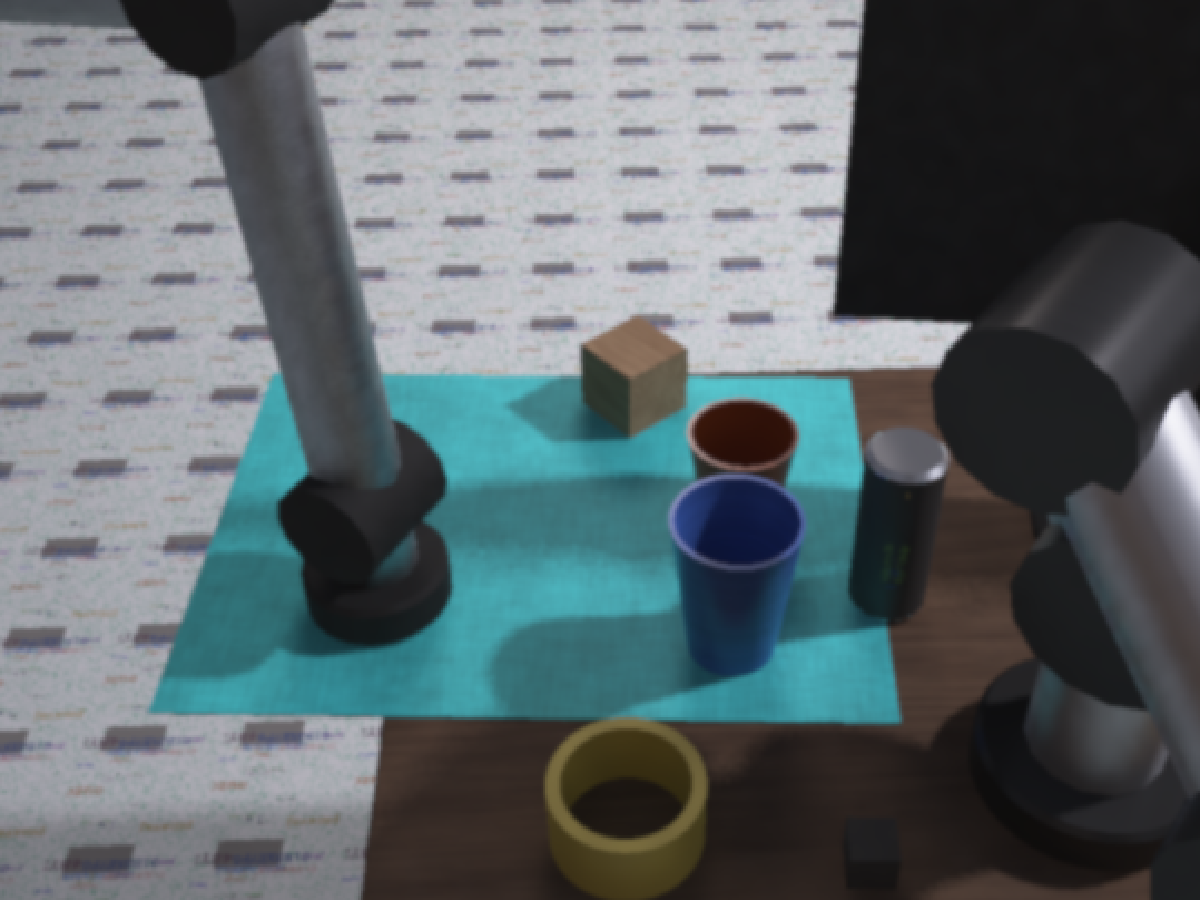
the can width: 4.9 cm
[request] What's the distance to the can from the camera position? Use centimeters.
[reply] That's 88.5 cm.
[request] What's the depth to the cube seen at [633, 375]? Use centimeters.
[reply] That's 106 cm.
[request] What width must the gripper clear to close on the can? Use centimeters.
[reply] 4.9 cm
